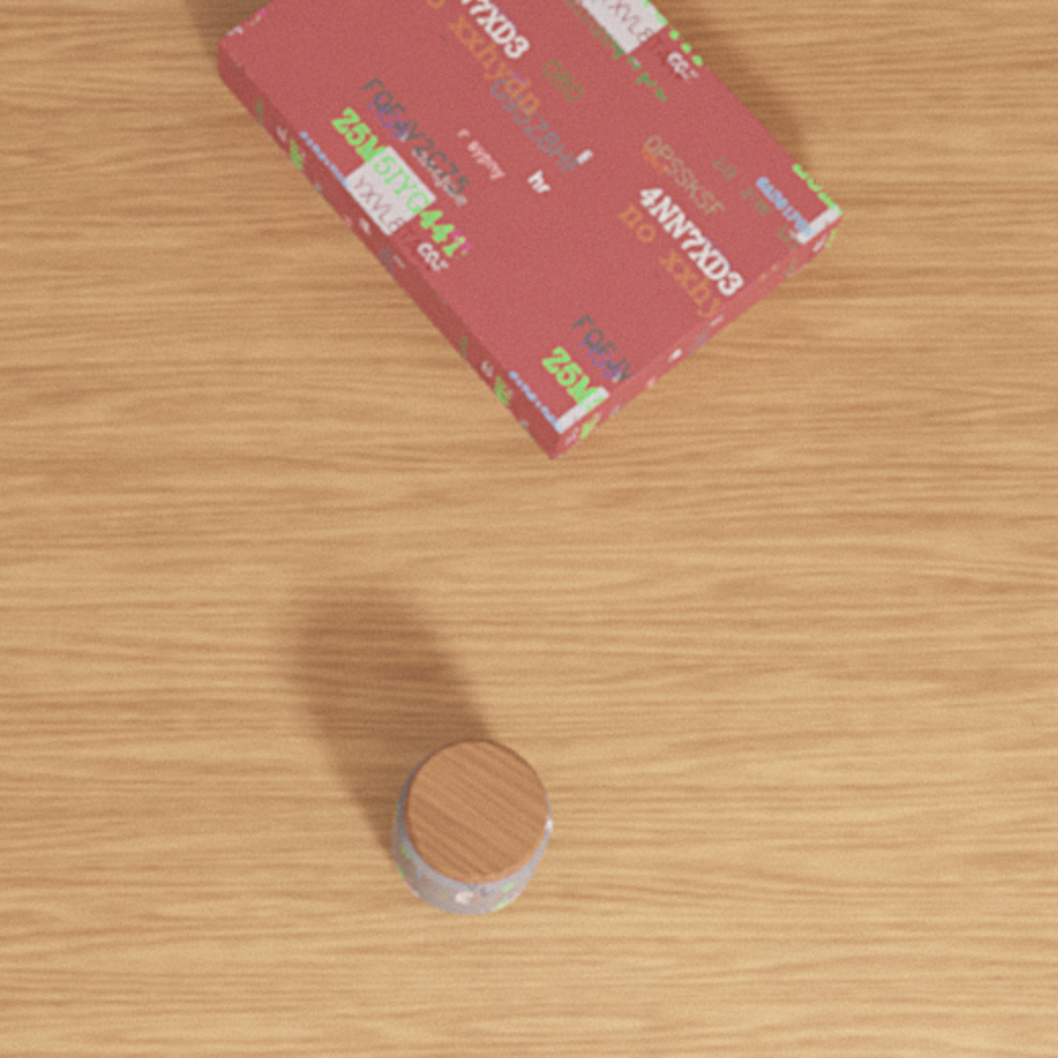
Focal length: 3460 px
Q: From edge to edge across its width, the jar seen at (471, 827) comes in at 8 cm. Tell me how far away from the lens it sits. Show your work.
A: Physical size = 8.0 cm (your figure)
Opposite edges: (397, 802), (541, 851)
Size in pixels = √((541 - 397)² + (851 - 802)²) = 152 px
Distance from the camera = focal length · physical size / size in pixels = 3460 · 8.0 / 152 = 182.1 cm
